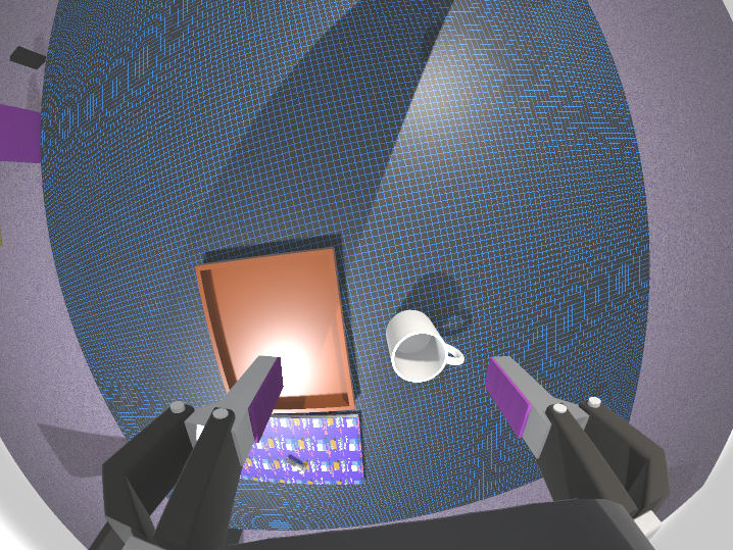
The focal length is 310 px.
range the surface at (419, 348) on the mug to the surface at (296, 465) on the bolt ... 295 millimeters
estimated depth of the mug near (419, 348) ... 434 millimeters
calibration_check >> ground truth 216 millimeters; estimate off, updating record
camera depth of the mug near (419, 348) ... 216 millimeters
